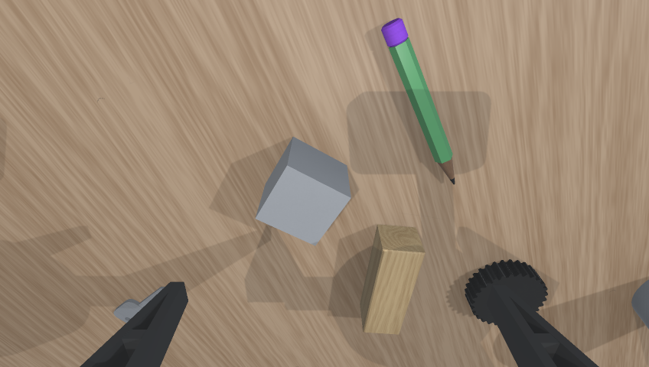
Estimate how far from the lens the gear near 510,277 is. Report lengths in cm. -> 22.3
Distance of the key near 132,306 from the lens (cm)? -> 25.3
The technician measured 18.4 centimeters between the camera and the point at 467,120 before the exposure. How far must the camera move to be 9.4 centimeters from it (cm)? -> 9
